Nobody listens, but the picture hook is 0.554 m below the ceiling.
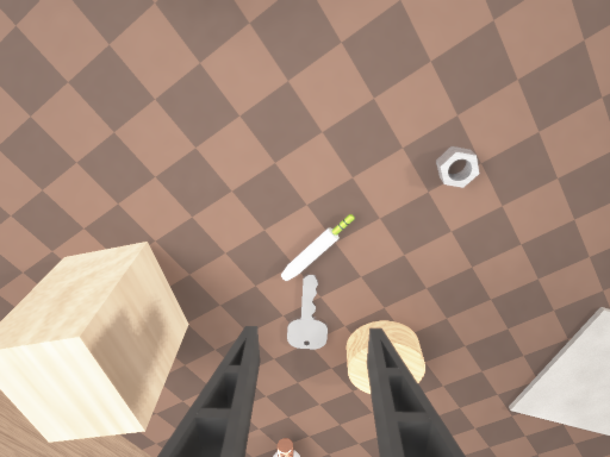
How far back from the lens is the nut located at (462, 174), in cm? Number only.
18.9
